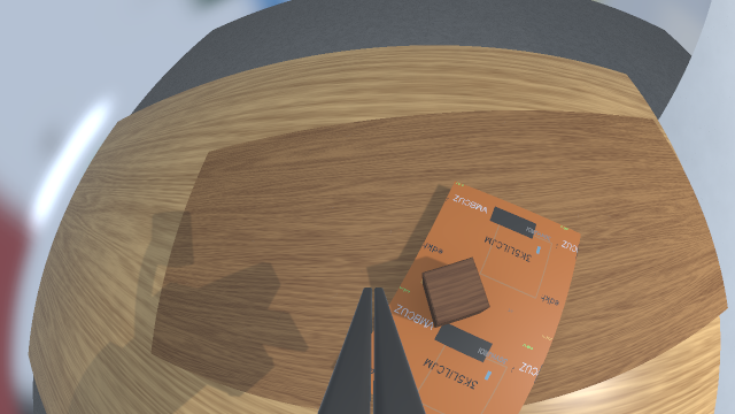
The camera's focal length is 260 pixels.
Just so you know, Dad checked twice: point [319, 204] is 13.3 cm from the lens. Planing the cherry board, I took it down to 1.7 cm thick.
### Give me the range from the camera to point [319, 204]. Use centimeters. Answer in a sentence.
The stated value is 13.3cm.

